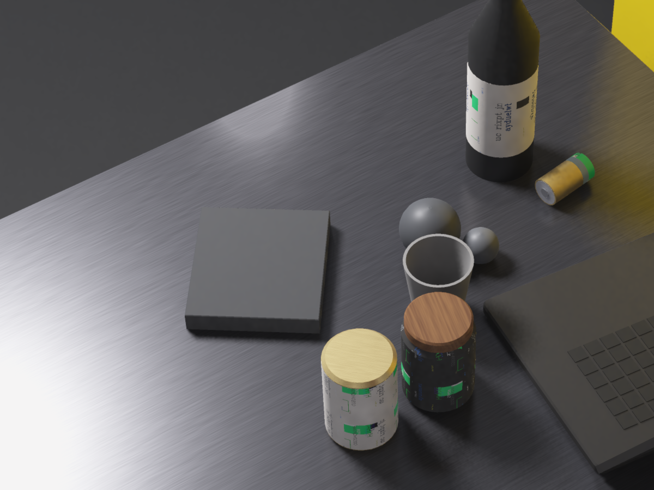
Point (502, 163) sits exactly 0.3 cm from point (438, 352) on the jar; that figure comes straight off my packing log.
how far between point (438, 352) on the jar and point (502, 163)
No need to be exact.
0.3 cm can't be right. It looks like about 0.3 m.
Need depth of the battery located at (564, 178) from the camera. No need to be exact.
2.2 m.
